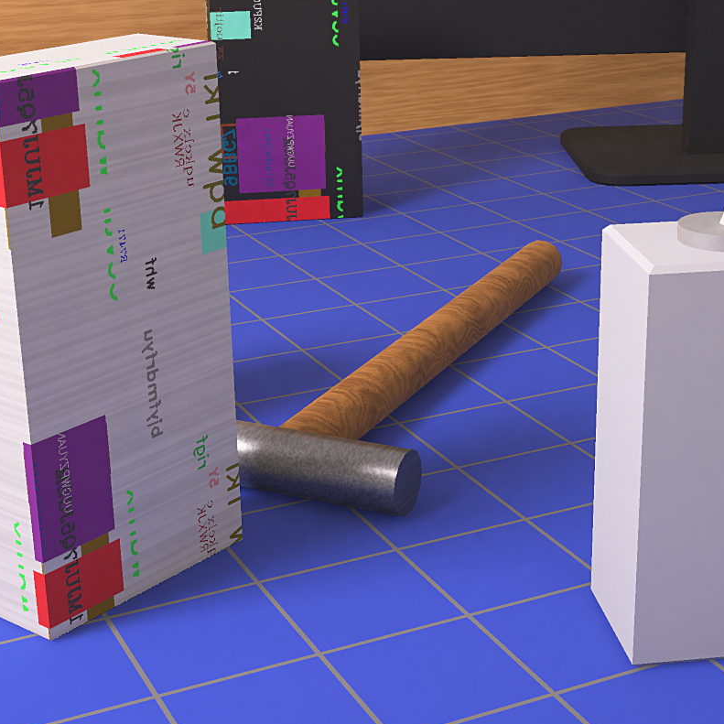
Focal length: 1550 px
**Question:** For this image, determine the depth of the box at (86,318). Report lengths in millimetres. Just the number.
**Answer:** 505

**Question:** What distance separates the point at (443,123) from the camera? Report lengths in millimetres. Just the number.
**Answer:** 1465

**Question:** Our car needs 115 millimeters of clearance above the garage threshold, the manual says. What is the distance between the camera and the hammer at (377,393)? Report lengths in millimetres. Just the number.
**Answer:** 677

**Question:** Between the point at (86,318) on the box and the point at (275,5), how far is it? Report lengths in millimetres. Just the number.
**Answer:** 527

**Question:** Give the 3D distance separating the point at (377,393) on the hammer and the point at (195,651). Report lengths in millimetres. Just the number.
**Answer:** 193

